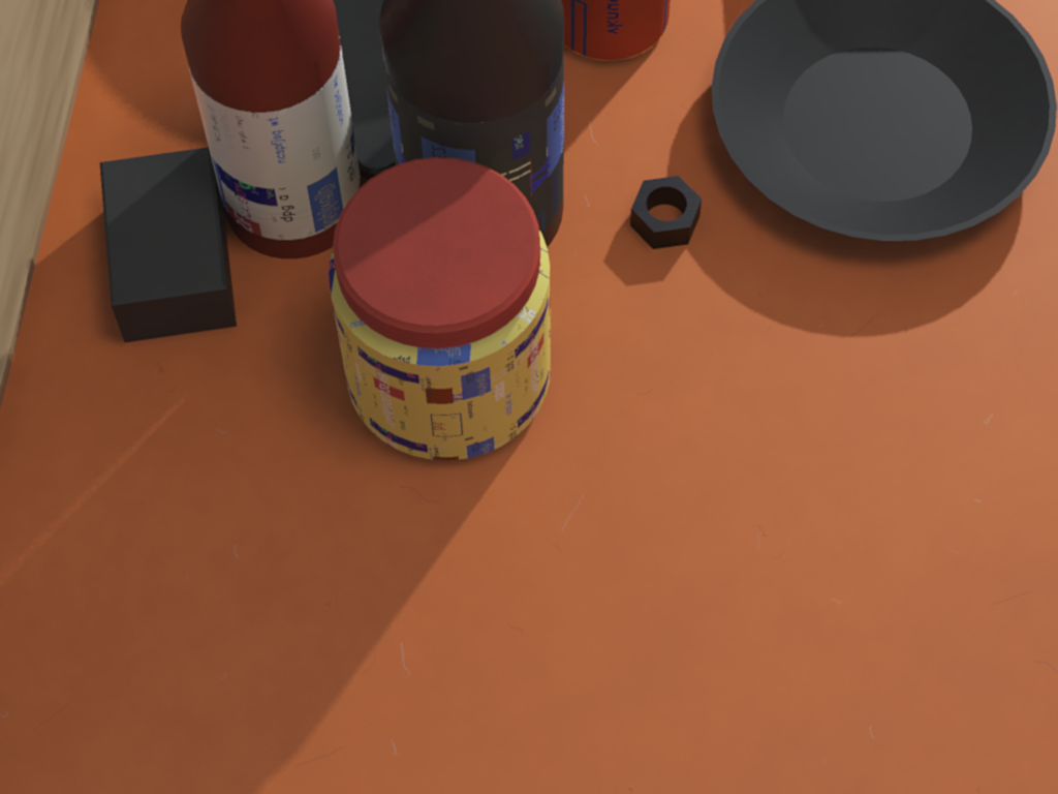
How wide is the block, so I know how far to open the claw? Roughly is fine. 5 centimeters
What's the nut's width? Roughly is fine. 3 centimeters
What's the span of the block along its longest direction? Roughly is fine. 7 centimeters
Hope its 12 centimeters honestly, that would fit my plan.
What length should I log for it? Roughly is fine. 7 centimeters
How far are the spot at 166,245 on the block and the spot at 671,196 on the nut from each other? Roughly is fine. 21 centimeters
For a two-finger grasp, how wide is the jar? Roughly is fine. 8 centimeters
